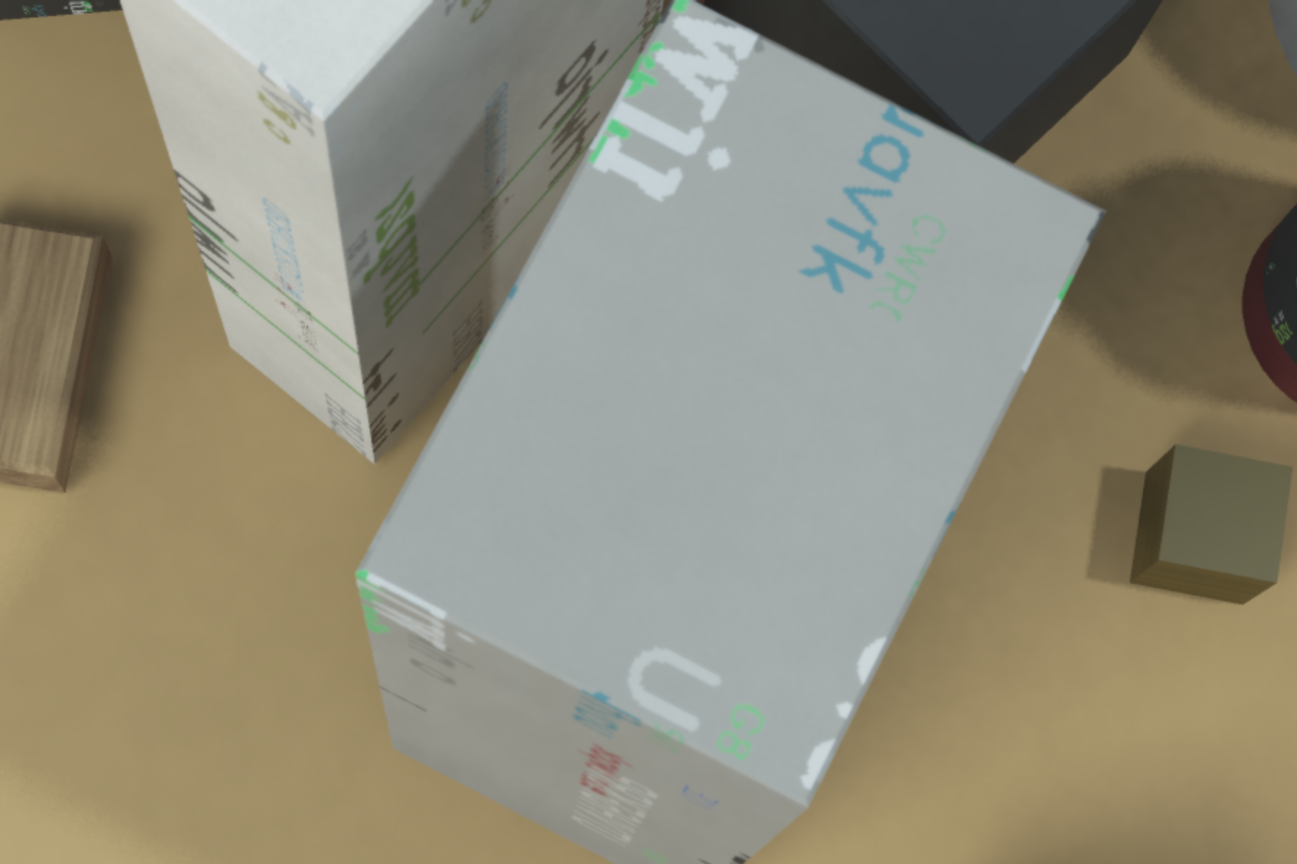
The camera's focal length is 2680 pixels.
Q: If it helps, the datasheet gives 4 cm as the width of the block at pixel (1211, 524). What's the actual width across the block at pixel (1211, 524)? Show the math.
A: Physical span = 4.0 cm (given)
No estimate is needed, so the answer is 4.0 cm.
